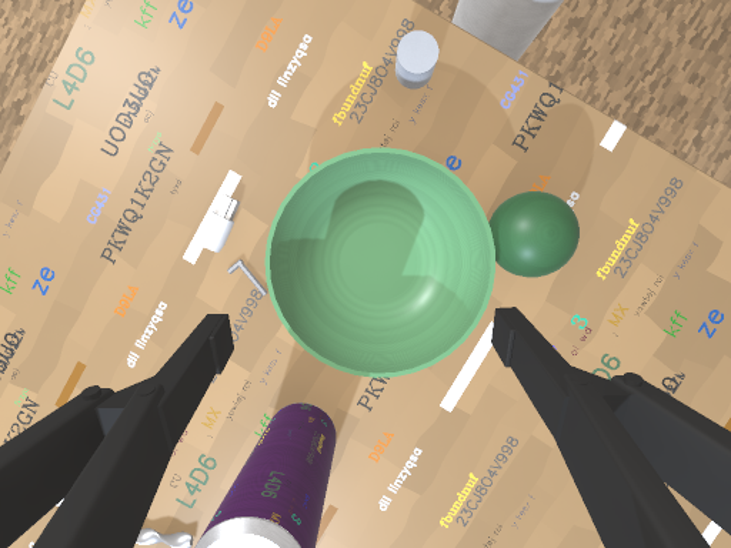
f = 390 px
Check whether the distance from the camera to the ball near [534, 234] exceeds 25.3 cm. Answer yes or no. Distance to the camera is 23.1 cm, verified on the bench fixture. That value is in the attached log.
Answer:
no
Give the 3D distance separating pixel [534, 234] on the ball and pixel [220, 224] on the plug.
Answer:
roughly 21 cm
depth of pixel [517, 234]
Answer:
roughly 23.6 cm
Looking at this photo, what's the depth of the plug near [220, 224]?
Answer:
roughly 27.9 cm
